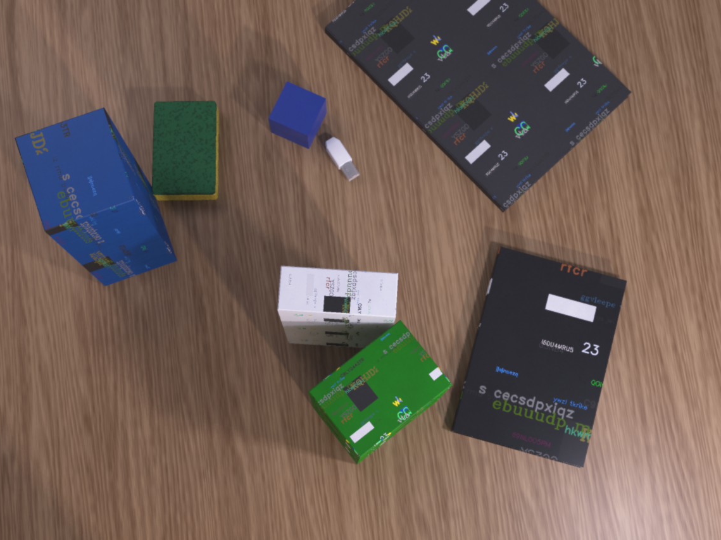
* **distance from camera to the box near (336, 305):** 34 inches
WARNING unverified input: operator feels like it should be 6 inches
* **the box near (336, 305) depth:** 34 inches
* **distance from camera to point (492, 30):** 43 inches
